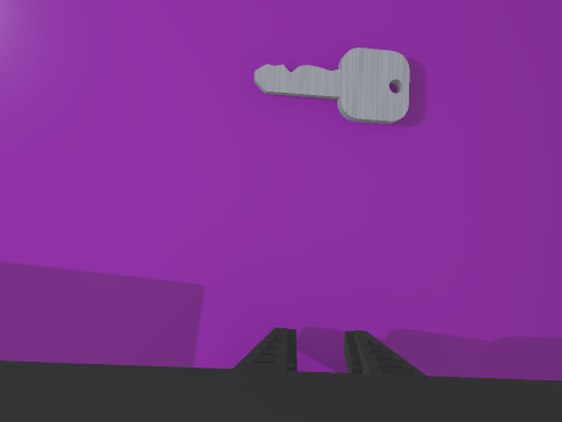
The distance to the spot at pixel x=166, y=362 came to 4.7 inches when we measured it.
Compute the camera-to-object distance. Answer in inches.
4.7 inches.
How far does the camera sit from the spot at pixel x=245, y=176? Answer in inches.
Around 4.9 inches.
